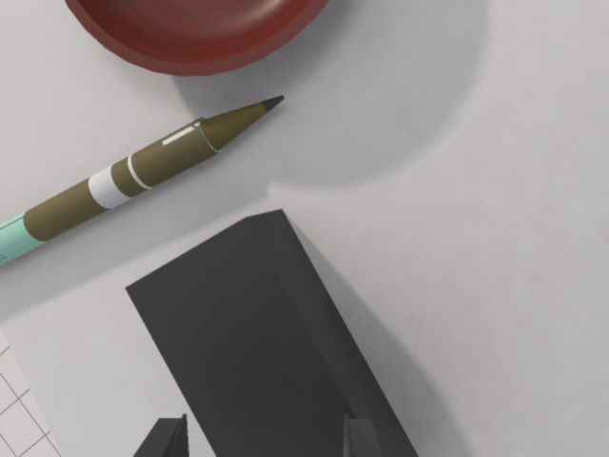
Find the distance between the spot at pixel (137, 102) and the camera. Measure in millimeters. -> 135 mm
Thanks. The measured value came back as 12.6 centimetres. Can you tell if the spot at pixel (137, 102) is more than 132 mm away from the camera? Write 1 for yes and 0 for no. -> 0
